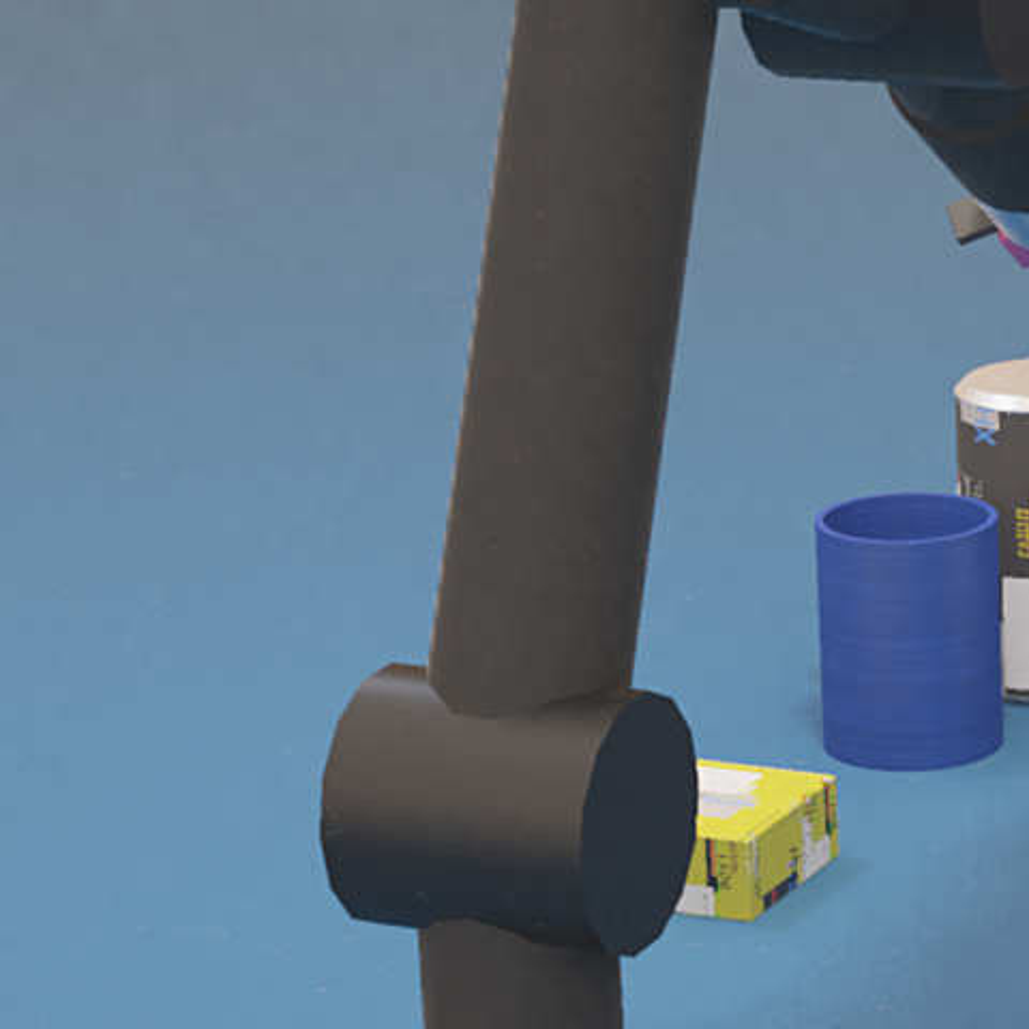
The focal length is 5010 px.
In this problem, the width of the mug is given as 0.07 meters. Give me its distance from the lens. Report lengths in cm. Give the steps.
Real size ≈ 7.0 cm (as stated)
Opposite edges: (820, 634), (1000, 629)
Size in the image = √((1000 - 820)² + (634 - 629)²) = 180 px
Depth = focal length × real size / size in the image = 5010 × 7.0 / 180 = 194.8 cm
